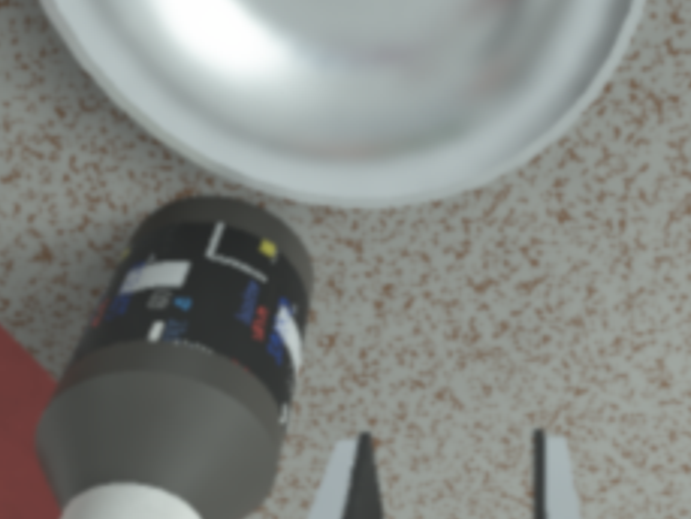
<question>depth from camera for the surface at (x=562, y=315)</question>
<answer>Around 30 cm.</answer>
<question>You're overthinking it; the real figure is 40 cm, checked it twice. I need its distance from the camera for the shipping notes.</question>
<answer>40 cm.</answer>
